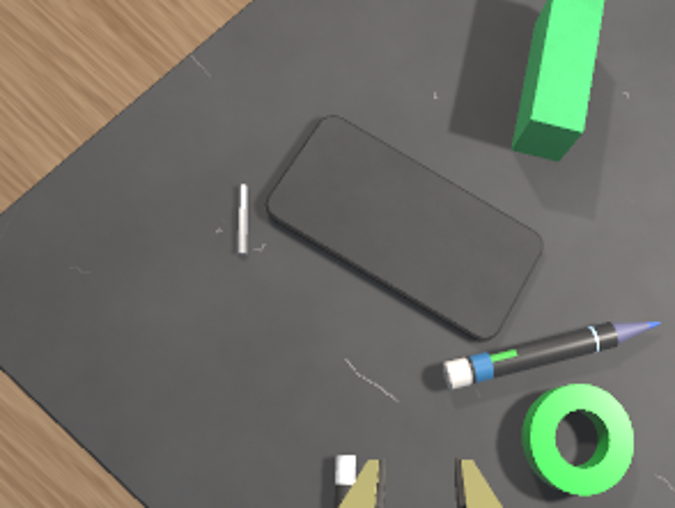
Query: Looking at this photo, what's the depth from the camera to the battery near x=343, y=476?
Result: 37.8 centimetres
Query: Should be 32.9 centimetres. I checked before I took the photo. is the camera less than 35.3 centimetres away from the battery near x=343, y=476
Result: yes
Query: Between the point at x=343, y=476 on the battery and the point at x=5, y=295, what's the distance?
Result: 18.4 centimetres
